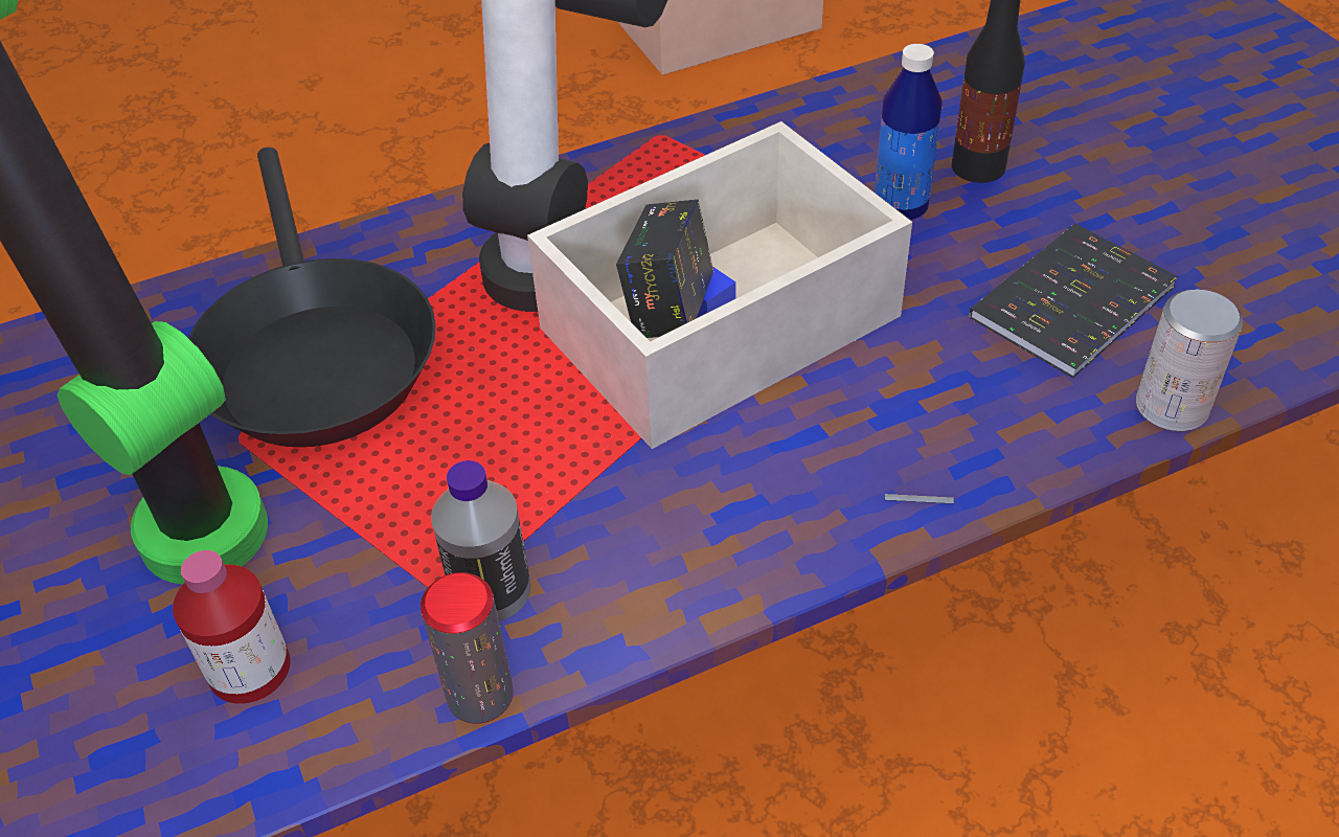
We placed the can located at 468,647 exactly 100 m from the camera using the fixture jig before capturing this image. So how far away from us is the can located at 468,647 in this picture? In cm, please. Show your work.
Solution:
100 m can't be right, so I'll go by the picture.
Real size ≈ 5.0 cm
Endpoints: (435, 657), (501, 638)
Size in the image = sqrt((501 - 435)^2 + (657 - 638)^2) = 69 px
Focal length ≈ 1380 px
Depth = focal length * real size / size in the image = 1380 * 5.0 / 69 = 100.0 cm
